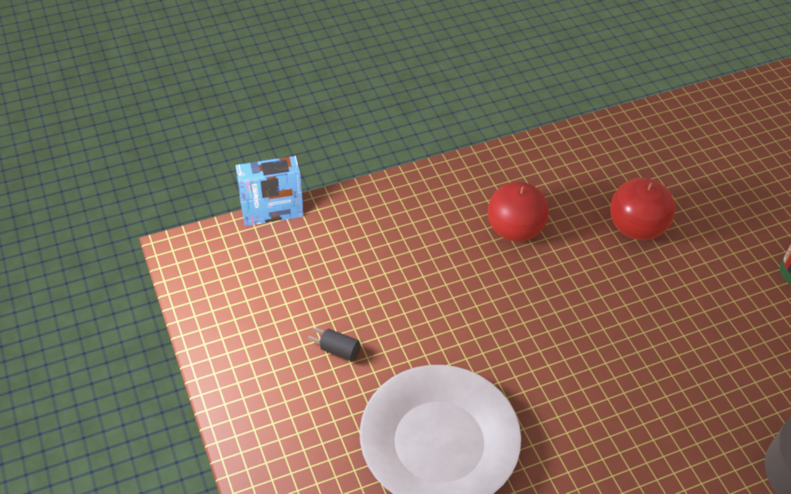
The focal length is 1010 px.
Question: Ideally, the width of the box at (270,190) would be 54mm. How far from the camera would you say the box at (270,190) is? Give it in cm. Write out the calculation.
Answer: Actual span ≈ 7.3 cm
Edges: (240, 195), (300, 186)
Span in the image = sqrt((300 - 240)^2 + (195 - 186)^2) = 61 px
Depth = focal length * actual span / span in the image = 1010 * 7.3 / 61 = 120.9 cm
